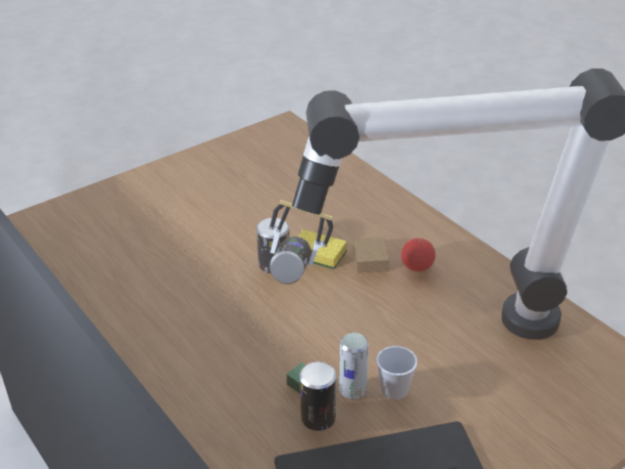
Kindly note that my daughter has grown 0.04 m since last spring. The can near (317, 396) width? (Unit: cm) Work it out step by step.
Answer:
Depth ≈ 162.0 cm
Opposite edges: (300, 396), (335, 396)
Span in the image = 335 − 300 = 35 px
Focal length ≈ 890 px
Actual span = depth × span in the image ÷ focal length = 162.0 × 35 ÷ 890 = 6.4 cm
